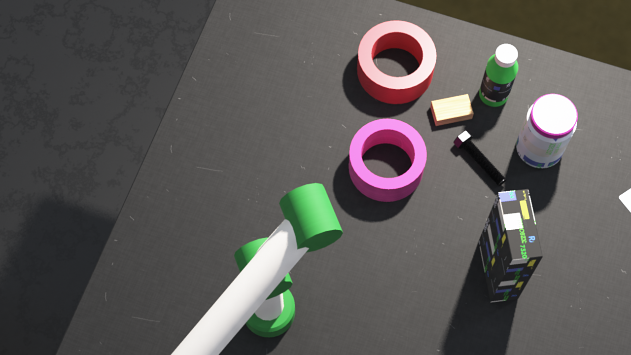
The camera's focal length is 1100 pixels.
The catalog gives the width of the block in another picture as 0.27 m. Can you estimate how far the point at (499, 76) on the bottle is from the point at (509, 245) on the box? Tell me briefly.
~0.3 m

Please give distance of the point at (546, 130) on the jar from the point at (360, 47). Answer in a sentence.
They're about 0.31 m apart.

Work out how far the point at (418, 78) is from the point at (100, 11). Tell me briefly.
1.18 m

